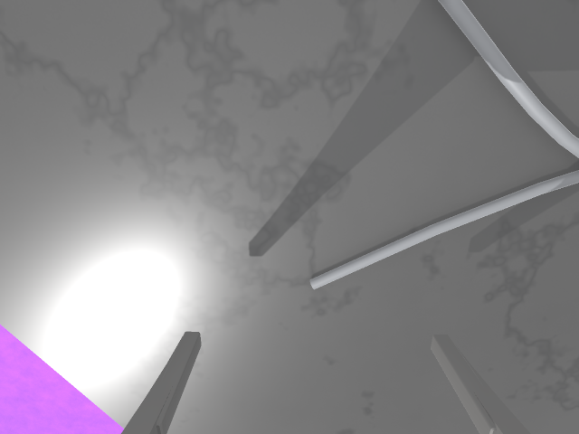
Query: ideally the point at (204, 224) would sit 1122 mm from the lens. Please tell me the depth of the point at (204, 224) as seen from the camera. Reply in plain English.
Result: The depth of the point at (204, 224) is 155 mm.
